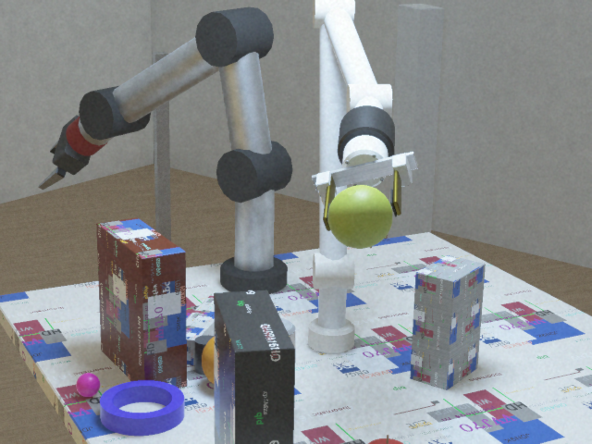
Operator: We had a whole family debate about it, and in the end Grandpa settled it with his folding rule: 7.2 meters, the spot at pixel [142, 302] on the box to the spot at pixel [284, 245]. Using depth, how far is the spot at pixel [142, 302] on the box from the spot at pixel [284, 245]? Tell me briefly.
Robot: Straight line: 7.2 meters.
